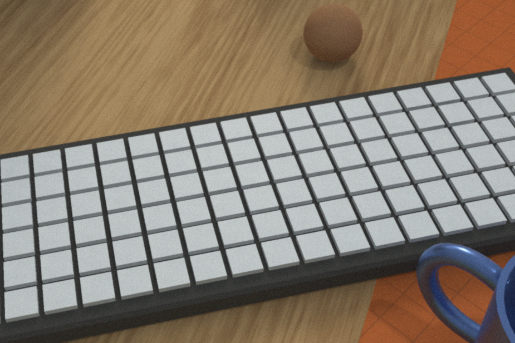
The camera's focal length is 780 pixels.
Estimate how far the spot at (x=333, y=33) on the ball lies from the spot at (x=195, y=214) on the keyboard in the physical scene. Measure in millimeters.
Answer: The vector from the spot at (x=195, y=214) on the keyboard to the spot at (x=333, y=33) on the ball has a length of 167 mm.
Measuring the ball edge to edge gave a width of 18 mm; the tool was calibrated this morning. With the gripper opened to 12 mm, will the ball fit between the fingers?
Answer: no
